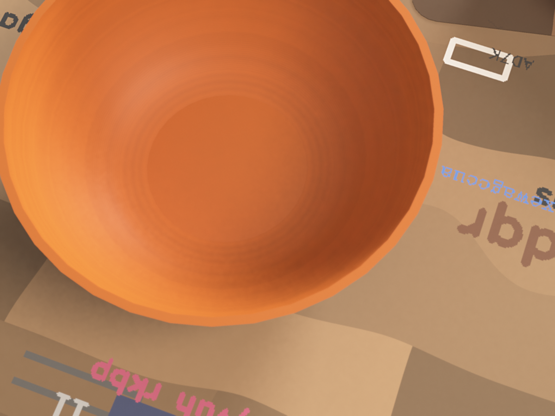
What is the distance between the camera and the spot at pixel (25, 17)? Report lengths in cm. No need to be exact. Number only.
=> 43
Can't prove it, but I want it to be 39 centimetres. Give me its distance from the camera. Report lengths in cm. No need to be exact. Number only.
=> 43
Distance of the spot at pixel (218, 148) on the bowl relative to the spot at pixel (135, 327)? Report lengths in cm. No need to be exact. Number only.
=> 7
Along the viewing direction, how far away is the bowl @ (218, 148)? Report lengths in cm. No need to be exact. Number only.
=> 40
